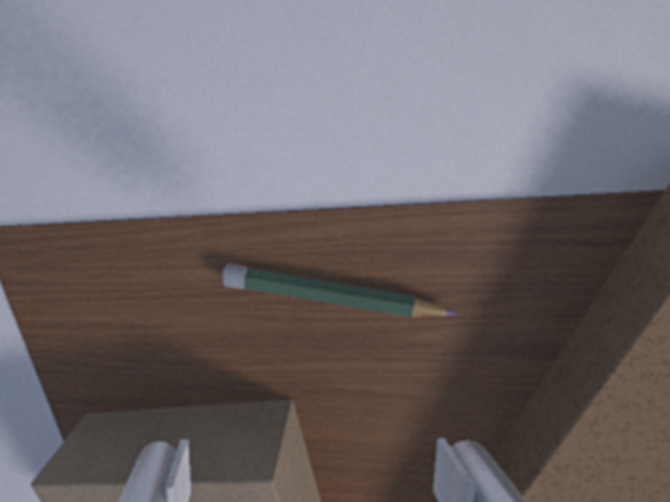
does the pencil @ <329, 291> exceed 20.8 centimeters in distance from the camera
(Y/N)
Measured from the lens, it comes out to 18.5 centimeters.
N.

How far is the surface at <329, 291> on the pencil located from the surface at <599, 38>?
11.4 centimeters

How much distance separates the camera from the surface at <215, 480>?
It's 17.5 centimeters away.

